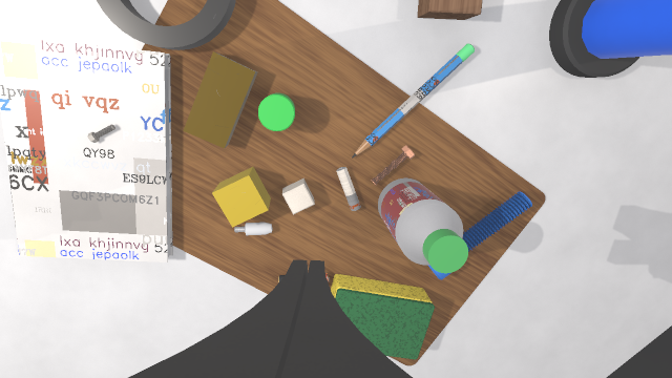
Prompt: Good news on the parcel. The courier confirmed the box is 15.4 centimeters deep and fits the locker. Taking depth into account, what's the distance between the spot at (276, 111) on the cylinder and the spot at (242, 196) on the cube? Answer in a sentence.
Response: They're about 8.1 centimeters apart.

